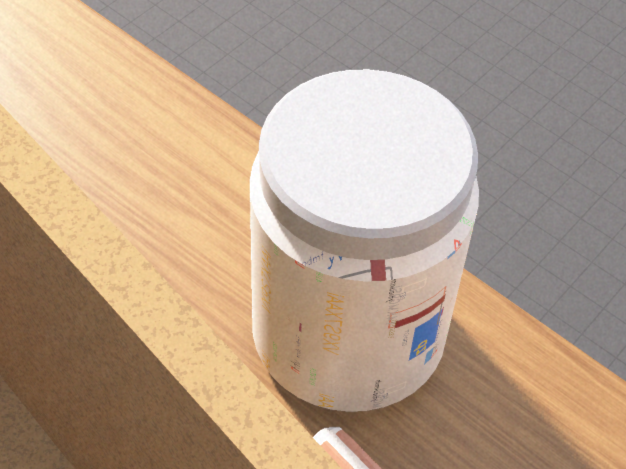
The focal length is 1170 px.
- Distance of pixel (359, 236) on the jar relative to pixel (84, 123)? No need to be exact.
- 20 cm
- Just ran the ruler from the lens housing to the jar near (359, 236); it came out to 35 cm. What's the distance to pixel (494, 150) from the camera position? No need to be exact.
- 140 cm
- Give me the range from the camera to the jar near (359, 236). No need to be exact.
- 35 cm
